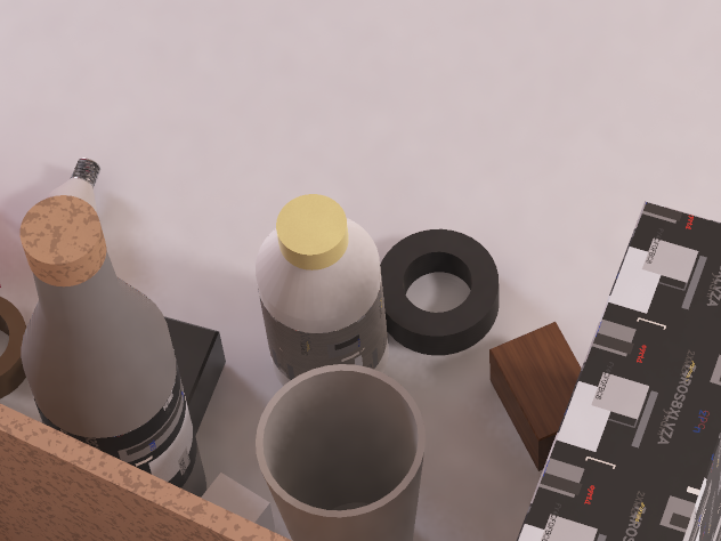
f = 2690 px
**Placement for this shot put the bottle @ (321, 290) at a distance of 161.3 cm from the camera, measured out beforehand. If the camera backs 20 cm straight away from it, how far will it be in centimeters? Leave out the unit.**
181.3

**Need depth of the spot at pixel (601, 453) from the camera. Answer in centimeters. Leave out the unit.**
138.9

